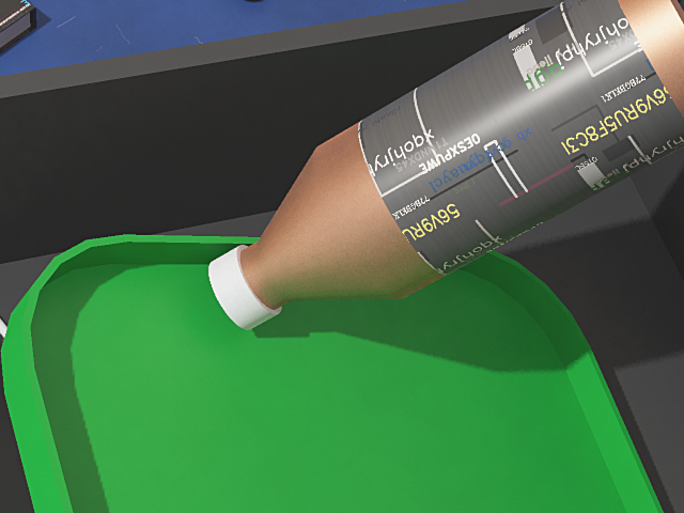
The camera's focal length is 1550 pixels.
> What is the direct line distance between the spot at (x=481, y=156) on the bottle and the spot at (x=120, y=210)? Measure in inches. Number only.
8.5
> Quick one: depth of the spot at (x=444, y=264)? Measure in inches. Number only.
21.9
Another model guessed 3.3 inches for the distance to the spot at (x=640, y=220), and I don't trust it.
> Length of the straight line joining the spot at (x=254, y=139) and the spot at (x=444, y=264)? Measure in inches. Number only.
6
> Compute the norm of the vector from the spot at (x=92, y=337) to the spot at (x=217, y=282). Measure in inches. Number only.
2.1
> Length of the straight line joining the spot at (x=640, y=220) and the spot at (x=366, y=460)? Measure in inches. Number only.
9.1
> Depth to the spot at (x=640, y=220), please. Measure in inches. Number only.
29.8
